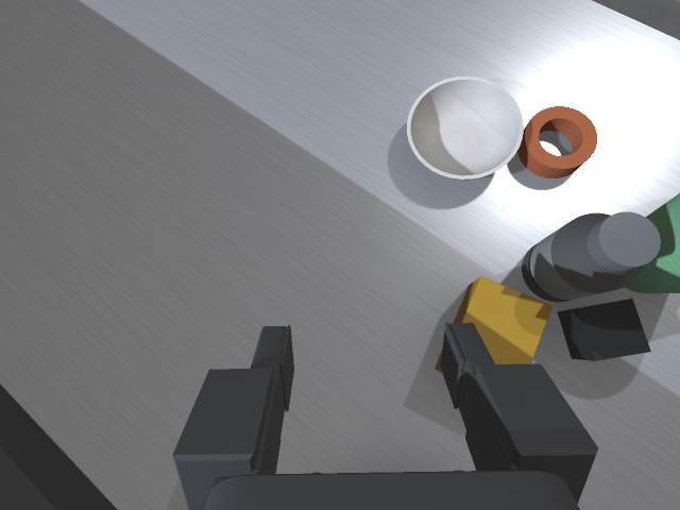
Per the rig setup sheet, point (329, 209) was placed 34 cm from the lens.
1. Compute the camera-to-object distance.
34 cm
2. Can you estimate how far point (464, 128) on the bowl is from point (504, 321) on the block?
16.9 cm
